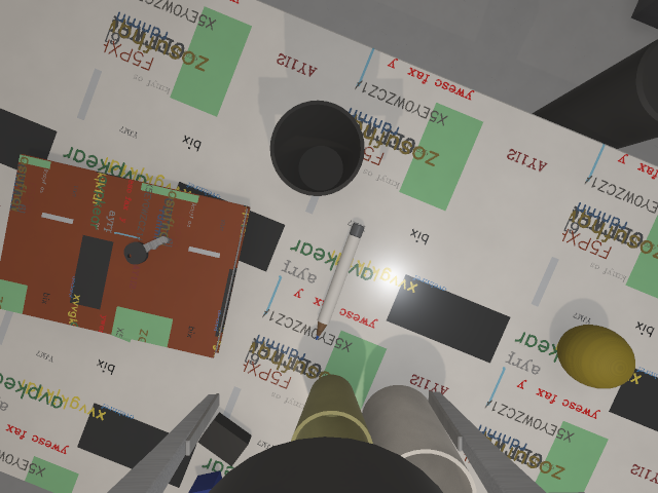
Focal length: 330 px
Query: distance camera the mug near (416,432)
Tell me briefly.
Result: Maybe 26cm.
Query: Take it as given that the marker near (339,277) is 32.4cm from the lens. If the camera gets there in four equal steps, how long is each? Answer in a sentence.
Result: That would be 8.1cm.
